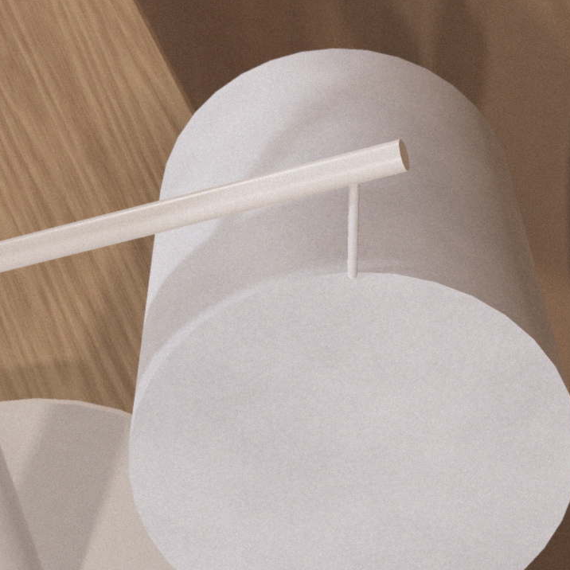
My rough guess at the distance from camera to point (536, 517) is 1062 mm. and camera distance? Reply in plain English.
I'd say 326 mm.

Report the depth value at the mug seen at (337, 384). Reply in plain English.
Depth: 309 mm.

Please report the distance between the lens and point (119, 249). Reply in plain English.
516 mm.

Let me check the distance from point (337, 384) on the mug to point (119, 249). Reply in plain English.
They're about 217 mm apart.

